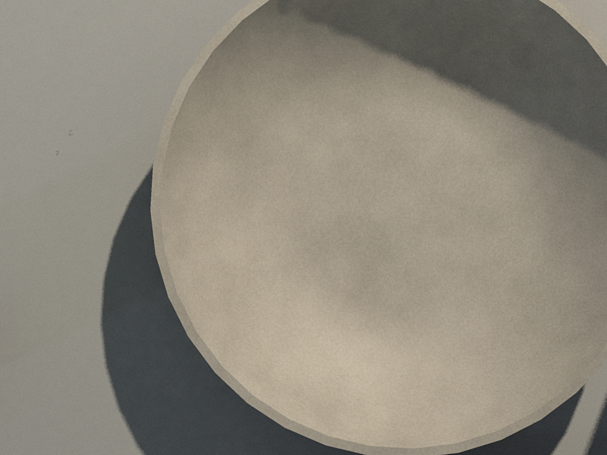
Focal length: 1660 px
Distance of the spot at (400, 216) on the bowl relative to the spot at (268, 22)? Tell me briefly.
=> Just about 3.1 inches.
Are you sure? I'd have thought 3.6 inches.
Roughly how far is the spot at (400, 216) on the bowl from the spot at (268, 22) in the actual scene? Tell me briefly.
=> approx 3.1 inches
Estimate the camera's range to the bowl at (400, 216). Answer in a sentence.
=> I'd say 21.9 inches.
